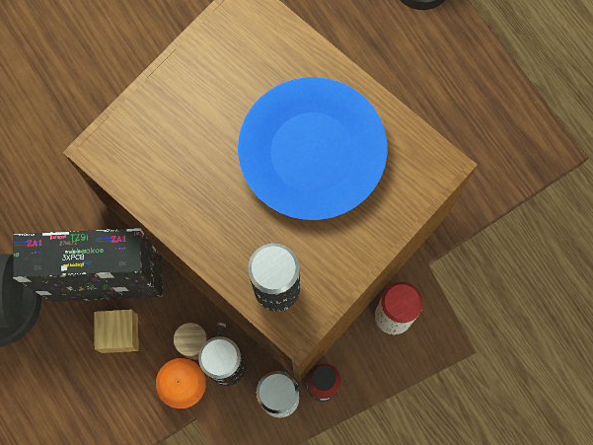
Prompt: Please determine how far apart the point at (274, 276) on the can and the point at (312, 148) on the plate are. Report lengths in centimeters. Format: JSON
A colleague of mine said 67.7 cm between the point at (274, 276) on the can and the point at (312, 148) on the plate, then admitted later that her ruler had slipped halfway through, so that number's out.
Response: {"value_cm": 22.4}

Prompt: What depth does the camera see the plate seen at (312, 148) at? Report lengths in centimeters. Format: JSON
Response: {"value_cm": 119.3}

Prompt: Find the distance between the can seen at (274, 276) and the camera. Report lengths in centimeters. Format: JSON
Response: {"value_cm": 102.7}

